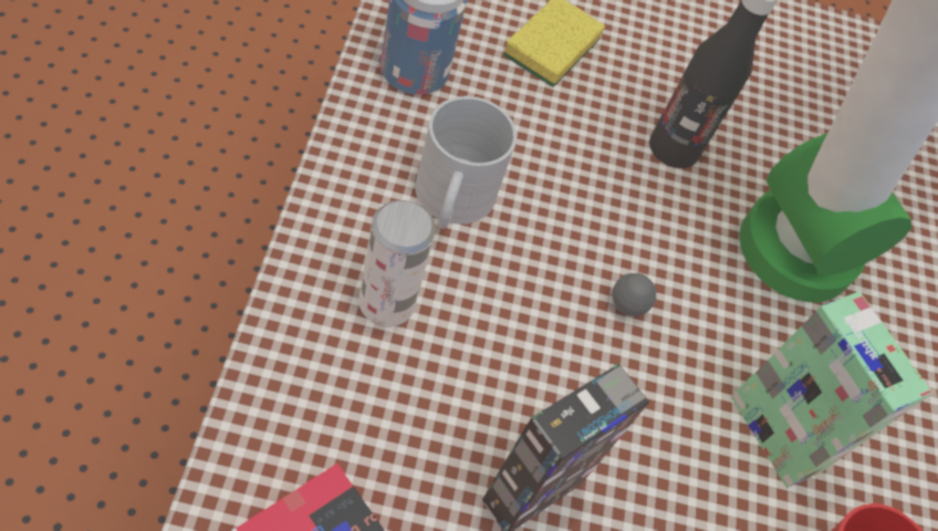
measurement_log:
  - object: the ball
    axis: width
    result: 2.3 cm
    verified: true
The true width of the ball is 2.3 cm.
